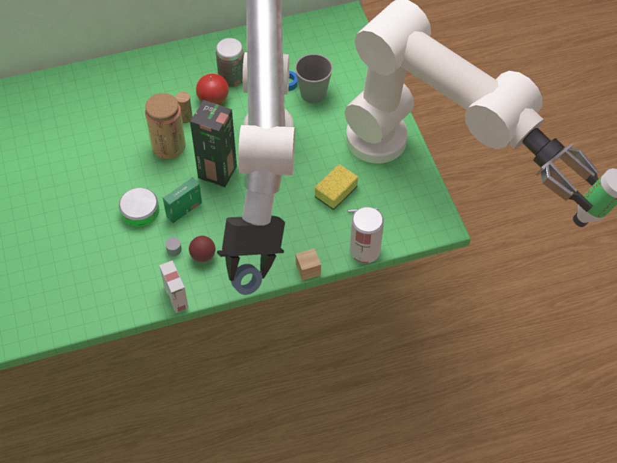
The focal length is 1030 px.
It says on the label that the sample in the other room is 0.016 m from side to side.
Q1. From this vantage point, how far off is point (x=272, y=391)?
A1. ~2.72 m.

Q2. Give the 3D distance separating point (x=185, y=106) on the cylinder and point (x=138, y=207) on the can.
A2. ~0.28 m.

